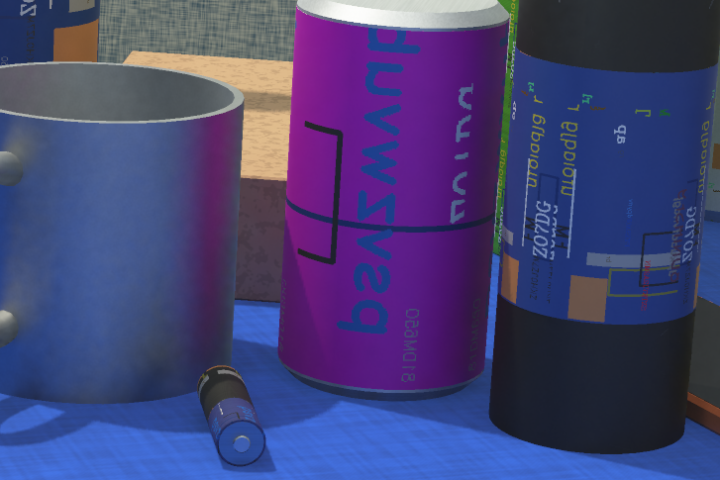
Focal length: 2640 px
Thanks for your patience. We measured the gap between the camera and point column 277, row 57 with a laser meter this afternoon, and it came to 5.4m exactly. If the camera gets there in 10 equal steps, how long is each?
0.54m
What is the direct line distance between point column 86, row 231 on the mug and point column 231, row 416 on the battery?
~0.105m
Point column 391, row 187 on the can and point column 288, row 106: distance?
~0.314m
